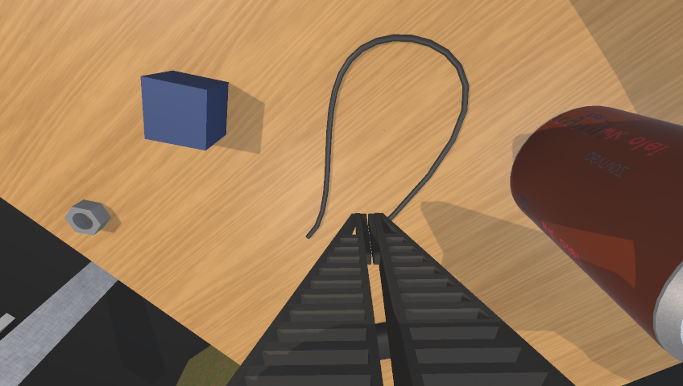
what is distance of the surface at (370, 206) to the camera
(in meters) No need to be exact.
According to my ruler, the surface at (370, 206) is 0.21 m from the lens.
0.21

